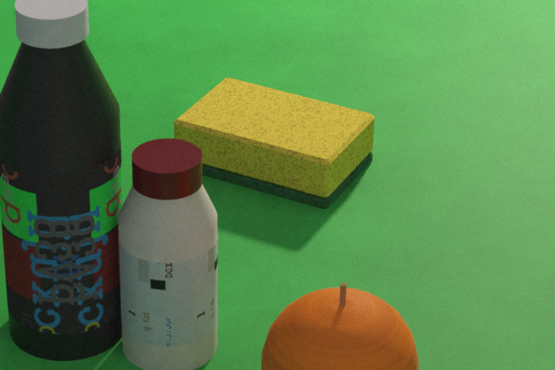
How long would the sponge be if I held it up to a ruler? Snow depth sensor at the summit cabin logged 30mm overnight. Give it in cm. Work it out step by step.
Depth ~ 90.0 cm
Endpoints: (178, 118), (366, 166)
Size in pixels = sqrt((366 - 178)**2 + (166 - 118)**2) = 194 px
Focal length ~ 1700 px
True size = depth * size in pixels / focal length = 90.0 * 194 / 1700 = 10.3 cm
